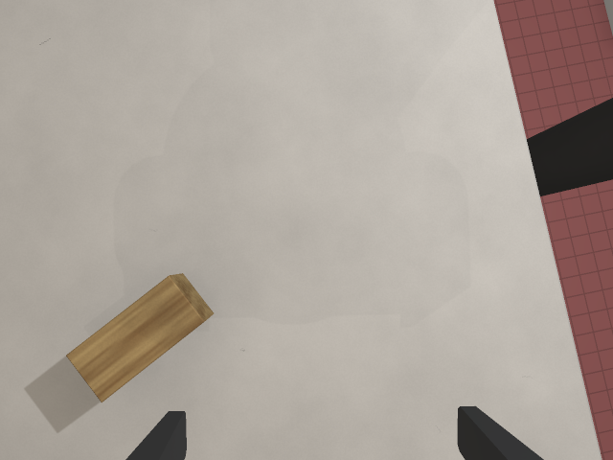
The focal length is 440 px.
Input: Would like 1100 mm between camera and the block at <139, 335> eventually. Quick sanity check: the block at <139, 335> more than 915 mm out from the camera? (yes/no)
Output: no
